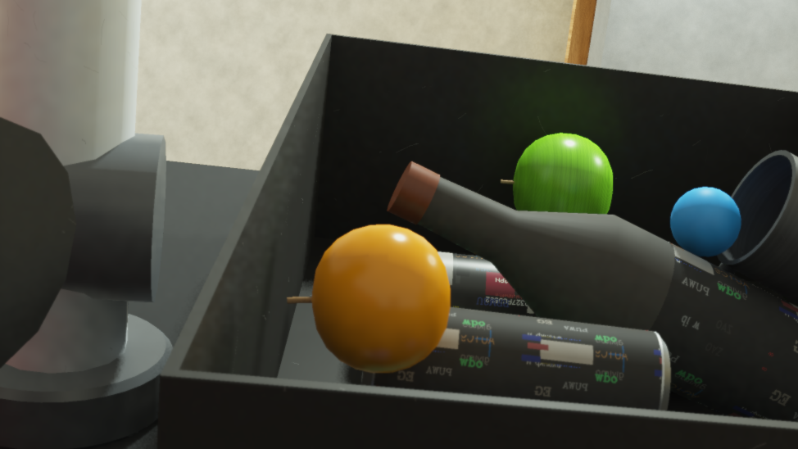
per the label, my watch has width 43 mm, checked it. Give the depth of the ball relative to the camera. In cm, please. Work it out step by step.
Physical span ≈ 3.9 cm
Edges: (670, 222), (741, 222)
Span in pixels = 741 - 670 = 71 px
Focal length ≈ 1140 px
Depth = focal length · physical span / span in pixels = 1140 · 3.9 / 71 = 62.6 cm
